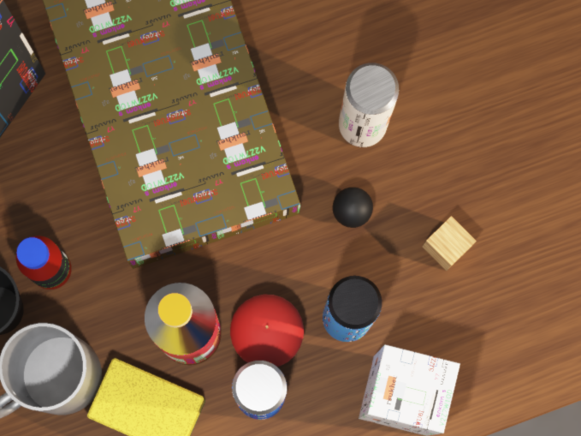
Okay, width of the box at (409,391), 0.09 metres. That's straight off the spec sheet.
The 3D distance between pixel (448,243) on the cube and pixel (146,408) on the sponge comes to 0.4 metres.
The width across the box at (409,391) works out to 0.09 metres.
